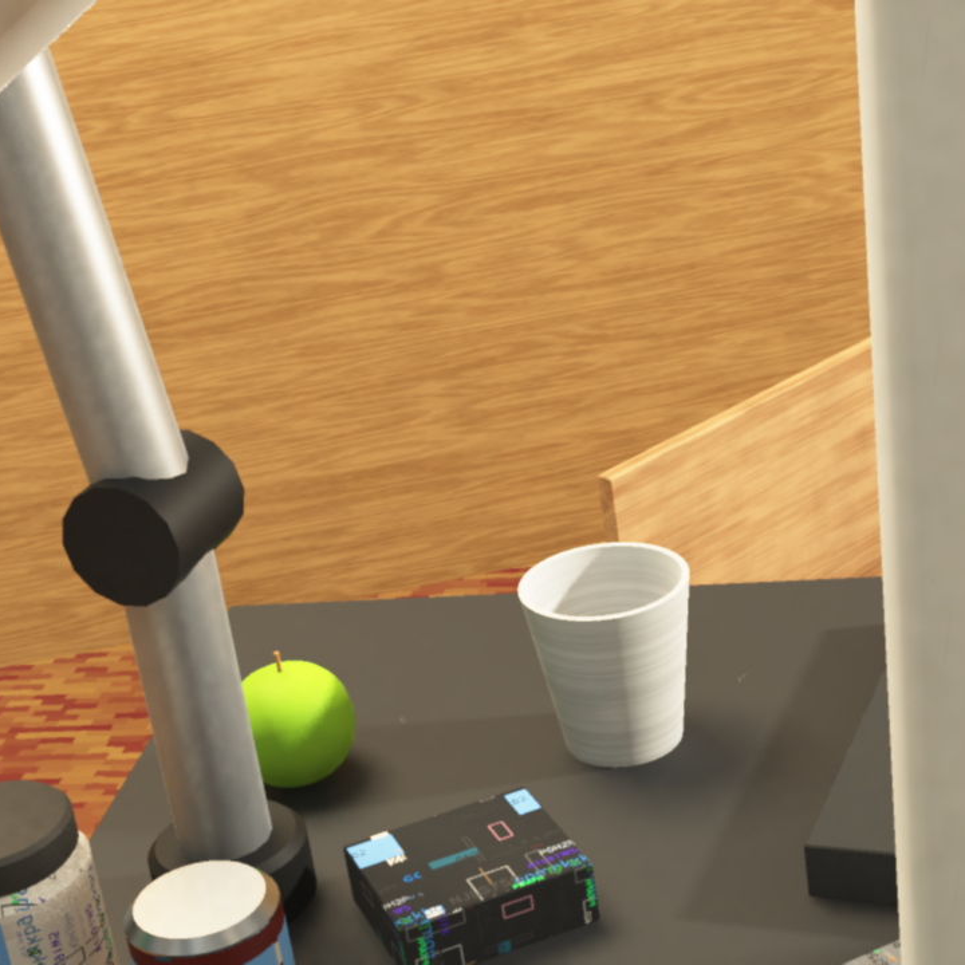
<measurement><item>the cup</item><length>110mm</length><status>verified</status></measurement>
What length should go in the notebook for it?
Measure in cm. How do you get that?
Actual size = 11.0 cm (as stated)
Answer: 11.0 cm
